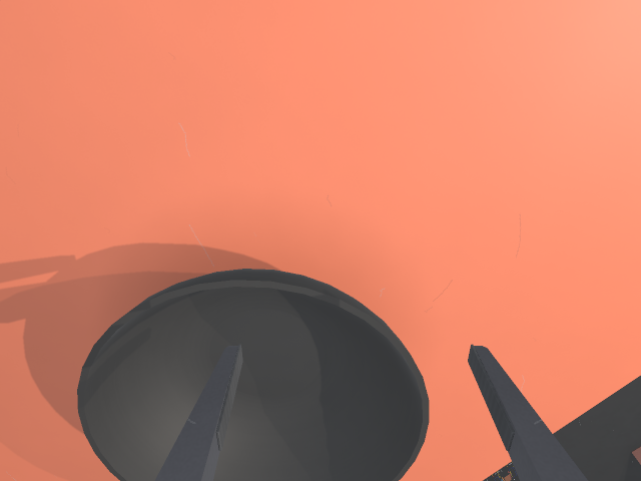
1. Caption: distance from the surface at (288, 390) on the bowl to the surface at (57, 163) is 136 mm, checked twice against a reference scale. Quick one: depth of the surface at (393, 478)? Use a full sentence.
Measured from the camera, the surface at (393, 478) is 173 mm away.
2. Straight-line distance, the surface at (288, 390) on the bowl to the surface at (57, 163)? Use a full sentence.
A straight line from the surface at (288, 390) on the bowl to the surface at (57, 163) would be 136 mm long.
